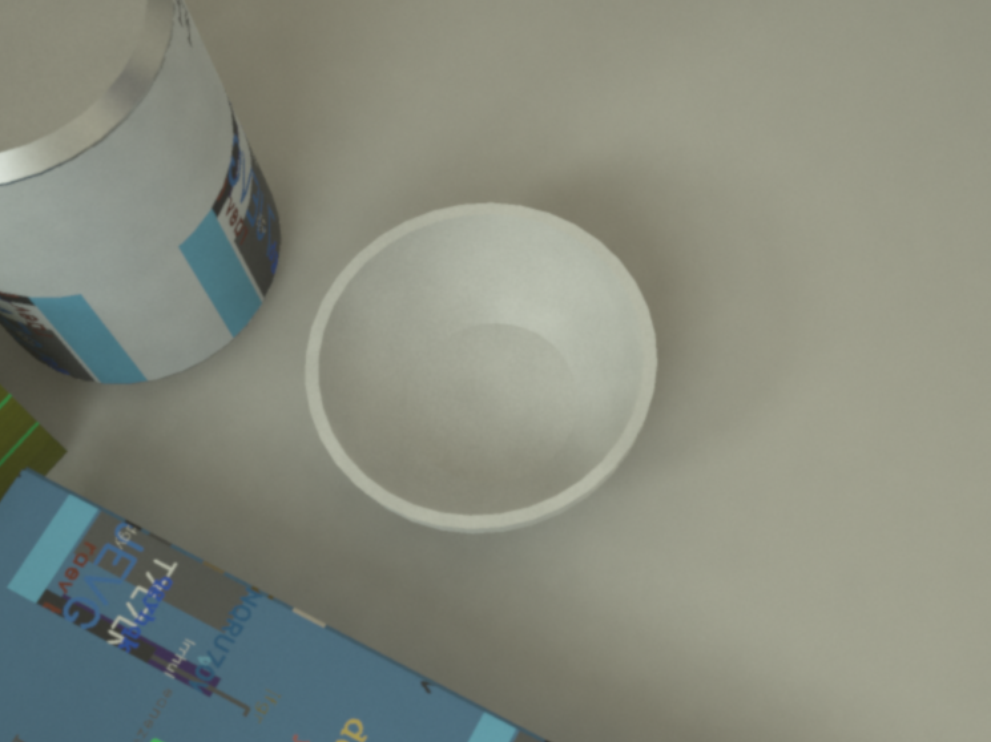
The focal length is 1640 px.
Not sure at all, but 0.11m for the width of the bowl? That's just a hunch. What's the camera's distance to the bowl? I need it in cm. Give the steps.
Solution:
Real size ≈ 8.0 cm
Opposite edges: (306, 368), (655, 368)
Size in pixels = 655 - 306 = 349 px
Distance from the camera = focal length × real size / size in pixels = 1640 × 8.0 / 349 = 37.6 cm
